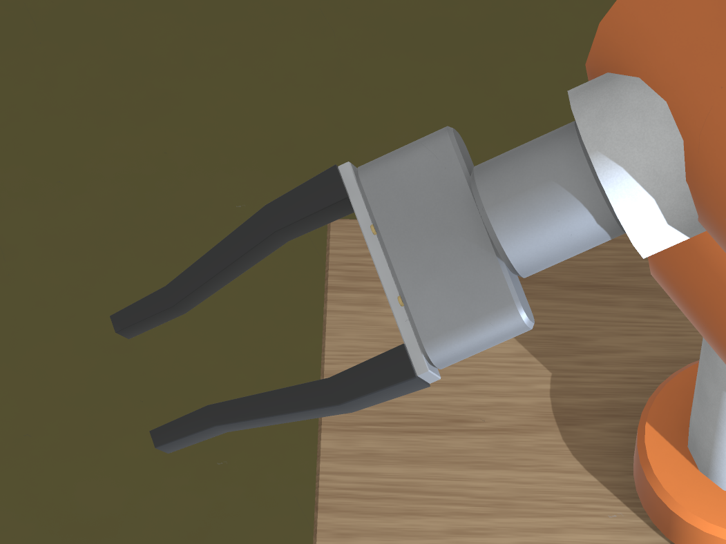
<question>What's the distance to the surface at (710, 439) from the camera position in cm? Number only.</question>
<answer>151.9</answer>
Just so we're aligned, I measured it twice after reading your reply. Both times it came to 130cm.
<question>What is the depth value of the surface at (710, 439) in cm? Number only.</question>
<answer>130</answer>
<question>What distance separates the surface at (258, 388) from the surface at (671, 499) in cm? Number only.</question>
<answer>84</answer>
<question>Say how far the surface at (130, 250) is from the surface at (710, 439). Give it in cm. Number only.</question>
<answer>97.8</answer>
